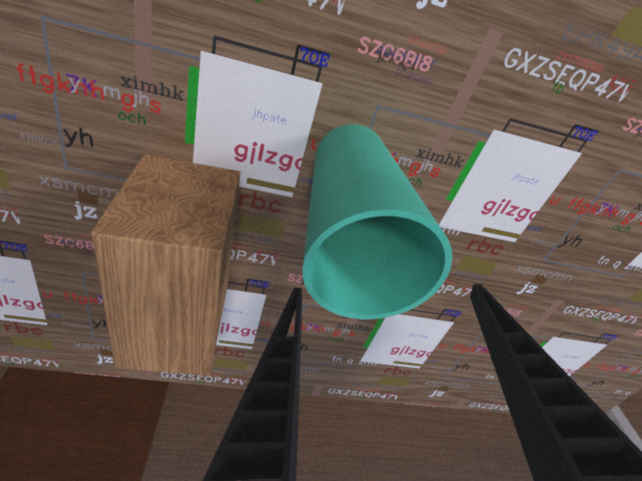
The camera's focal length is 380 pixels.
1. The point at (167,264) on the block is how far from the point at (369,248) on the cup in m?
roughly 0.109 m
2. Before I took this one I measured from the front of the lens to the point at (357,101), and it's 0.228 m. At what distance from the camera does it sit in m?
0.228 m
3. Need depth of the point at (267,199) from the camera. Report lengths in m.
roughly 0.268 m
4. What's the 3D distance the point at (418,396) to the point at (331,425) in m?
roughly 2.233 m
